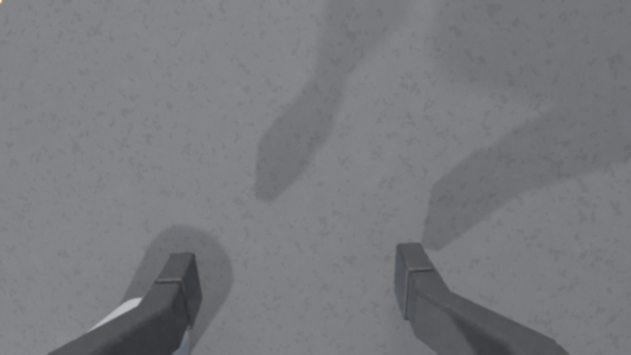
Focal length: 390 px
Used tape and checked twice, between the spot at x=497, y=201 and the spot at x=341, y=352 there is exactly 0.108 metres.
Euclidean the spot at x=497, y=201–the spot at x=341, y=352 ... 0.108 metres.
